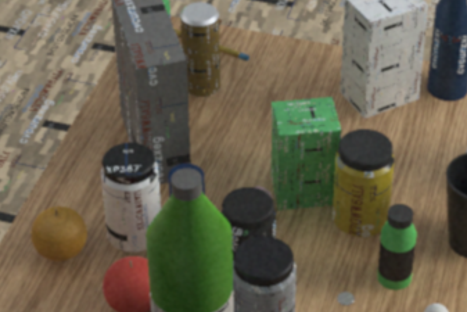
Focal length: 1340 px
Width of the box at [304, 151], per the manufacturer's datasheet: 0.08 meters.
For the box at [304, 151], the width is 0.08 meters.
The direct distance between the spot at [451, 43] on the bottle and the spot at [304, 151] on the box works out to 0.31 meters.
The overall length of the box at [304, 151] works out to 0.15 meters.
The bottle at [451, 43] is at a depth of 1.89 meters.
